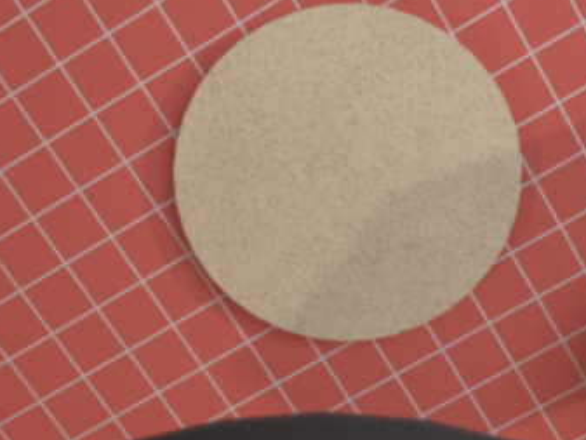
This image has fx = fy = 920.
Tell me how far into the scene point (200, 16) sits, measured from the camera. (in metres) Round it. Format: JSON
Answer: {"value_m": 0.22}
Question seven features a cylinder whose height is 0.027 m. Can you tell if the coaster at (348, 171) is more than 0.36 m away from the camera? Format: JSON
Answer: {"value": false}
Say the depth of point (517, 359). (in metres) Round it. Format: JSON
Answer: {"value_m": 0.25}
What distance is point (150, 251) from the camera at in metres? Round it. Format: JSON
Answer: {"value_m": 0.24}
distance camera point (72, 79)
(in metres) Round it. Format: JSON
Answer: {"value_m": 0.23}
